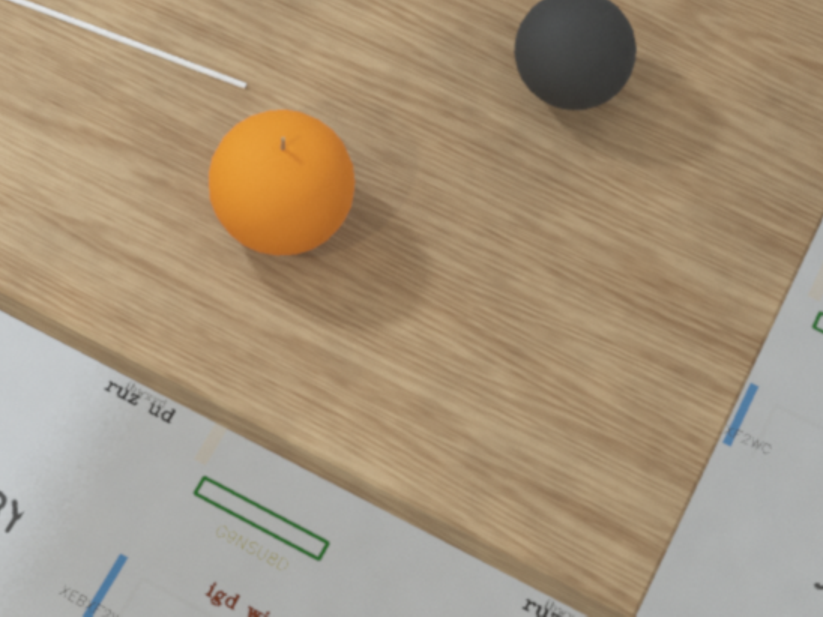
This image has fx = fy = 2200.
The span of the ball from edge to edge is 65mm.
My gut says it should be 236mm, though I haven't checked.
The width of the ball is 65mm.
